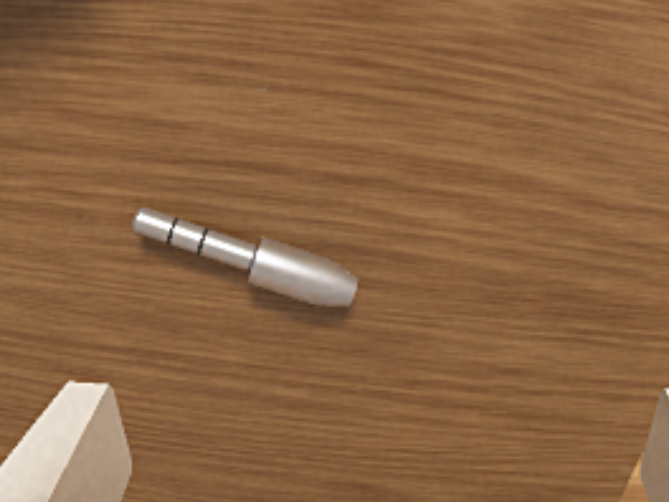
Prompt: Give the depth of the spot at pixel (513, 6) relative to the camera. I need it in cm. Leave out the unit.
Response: 14.5

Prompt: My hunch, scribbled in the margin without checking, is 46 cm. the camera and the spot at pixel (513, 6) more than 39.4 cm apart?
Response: Nope.

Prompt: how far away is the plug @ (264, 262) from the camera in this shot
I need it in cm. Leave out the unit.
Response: 16.5

